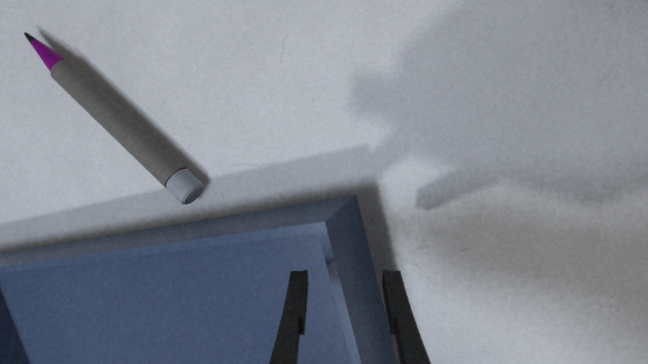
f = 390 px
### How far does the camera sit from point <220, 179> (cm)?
18.7 centimetres.

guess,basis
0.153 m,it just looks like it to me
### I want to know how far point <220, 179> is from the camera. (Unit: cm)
18.7 centimetres.

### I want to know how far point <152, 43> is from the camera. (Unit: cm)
18.3 centimetres.

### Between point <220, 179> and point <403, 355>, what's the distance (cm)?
12 centimetres.

